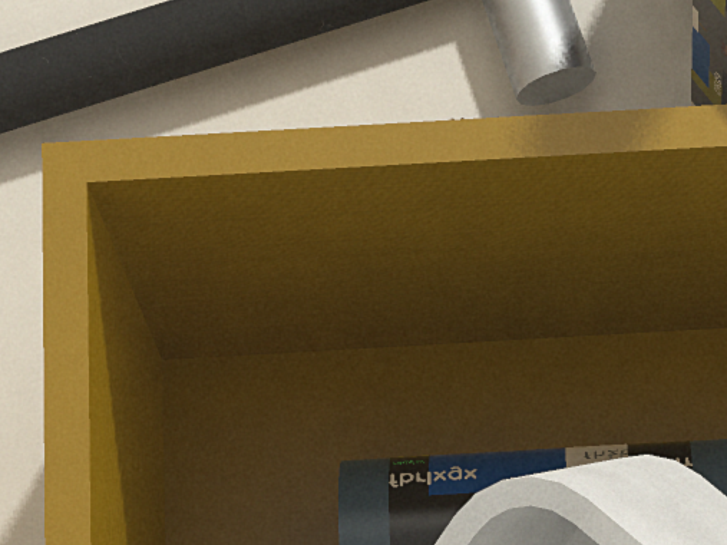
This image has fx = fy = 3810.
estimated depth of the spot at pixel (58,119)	1243 mm
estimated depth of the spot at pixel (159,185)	1058 mm
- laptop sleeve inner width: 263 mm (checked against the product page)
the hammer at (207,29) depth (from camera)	1223 mm
